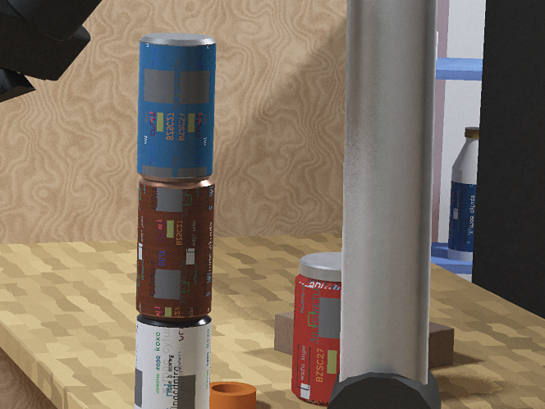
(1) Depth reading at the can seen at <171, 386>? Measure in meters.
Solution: 1.94
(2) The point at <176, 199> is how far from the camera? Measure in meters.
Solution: 1.91
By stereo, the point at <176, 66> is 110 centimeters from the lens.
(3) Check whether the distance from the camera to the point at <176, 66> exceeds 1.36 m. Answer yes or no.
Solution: no
